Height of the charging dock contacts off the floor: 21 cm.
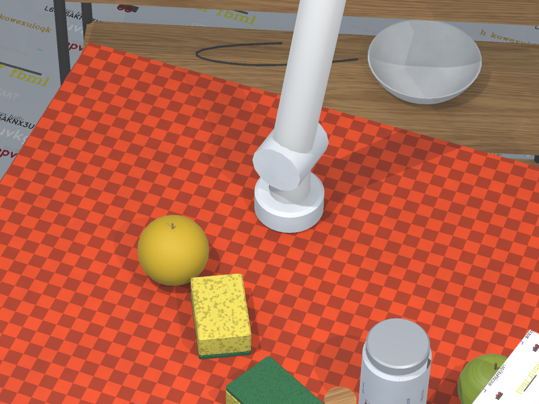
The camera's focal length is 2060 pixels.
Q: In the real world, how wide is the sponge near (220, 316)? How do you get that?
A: Distance ≈ 229.0 cm
Edge pixels: (193, 319), (247, 312)
Size in pixels = √((247 - 193)² + (319 - 312)²) = 54 px
Actual size = distance × size in pixels / focal length = 229.0 × 54 / 2060 = 6.0 cm
